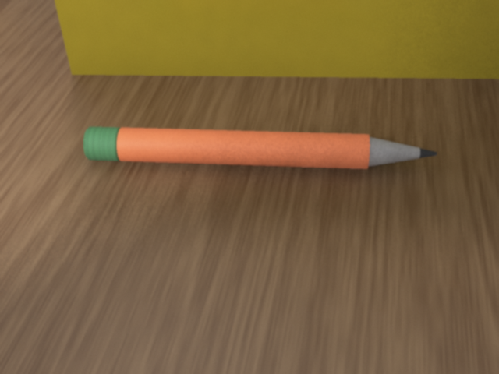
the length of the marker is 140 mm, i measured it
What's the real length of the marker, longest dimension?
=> 140 mm.
